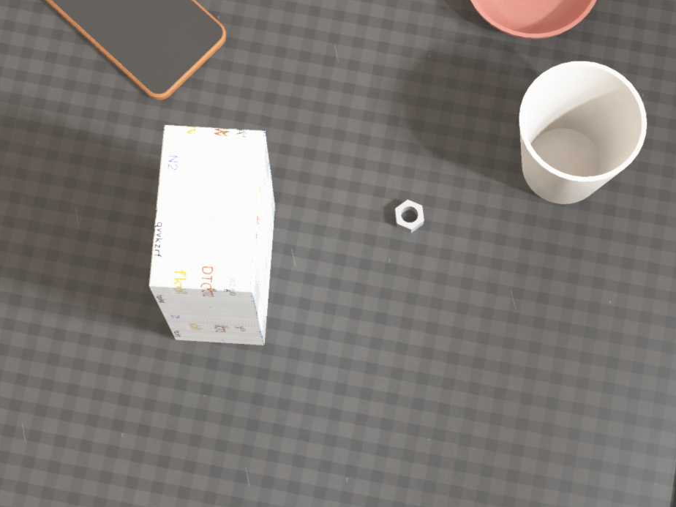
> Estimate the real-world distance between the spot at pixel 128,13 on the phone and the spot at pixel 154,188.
roughly 134 millimetres
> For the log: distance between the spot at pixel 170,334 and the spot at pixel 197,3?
roughly 249 millimetres
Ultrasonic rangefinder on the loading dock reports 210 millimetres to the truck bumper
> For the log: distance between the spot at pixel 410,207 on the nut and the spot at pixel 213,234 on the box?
roughly 210 millimetres
